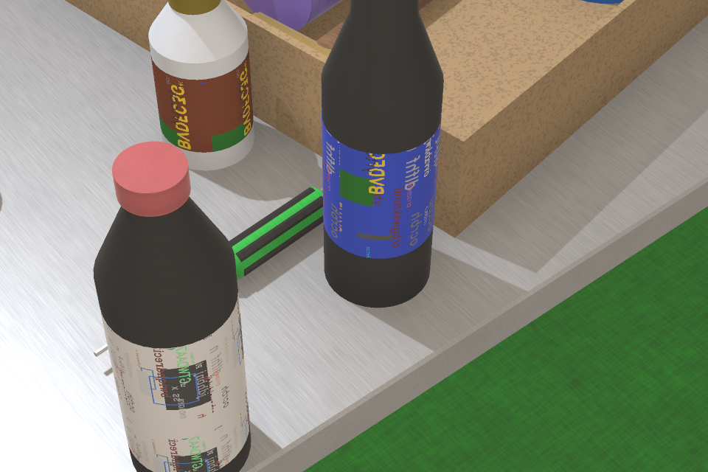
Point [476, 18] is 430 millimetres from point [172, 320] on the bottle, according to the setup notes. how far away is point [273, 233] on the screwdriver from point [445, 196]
99 millimetres
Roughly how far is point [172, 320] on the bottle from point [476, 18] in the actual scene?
430 millimetres
